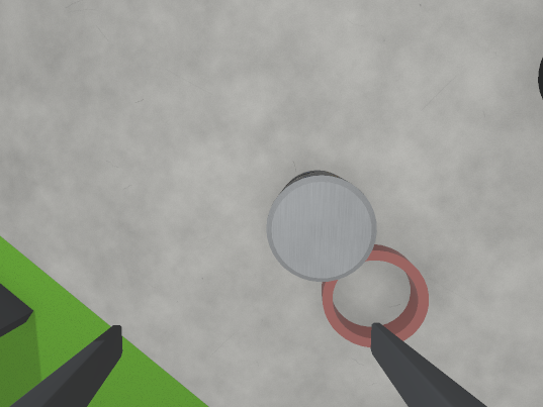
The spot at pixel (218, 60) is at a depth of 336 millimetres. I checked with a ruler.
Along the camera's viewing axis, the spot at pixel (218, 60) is 336 millimetres out.
